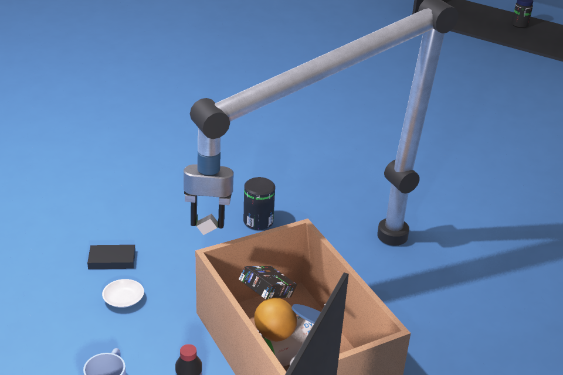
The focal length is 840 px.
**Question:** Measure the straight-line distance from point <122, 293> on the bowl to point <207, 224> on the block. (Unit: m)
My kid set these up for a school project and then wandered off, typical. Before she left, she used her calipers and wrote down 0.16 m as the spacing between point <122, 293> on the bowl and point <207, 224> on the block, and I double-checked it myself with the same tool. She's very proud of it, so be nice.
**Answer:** 0.16 m

